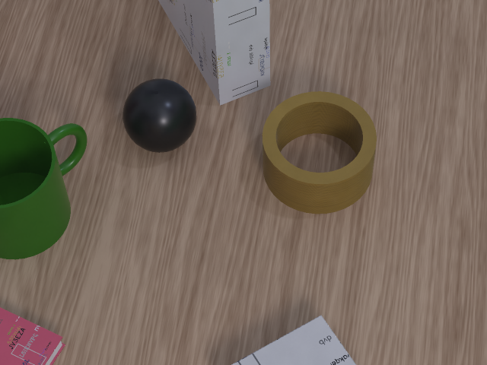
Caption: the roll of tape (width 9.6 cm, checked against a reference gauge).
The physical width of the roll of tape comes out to 9.6 cm.
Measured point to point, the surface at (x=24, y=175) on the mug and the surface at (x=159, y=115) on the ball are 13.9 cm apart.
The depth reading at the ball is 99.1 cm.
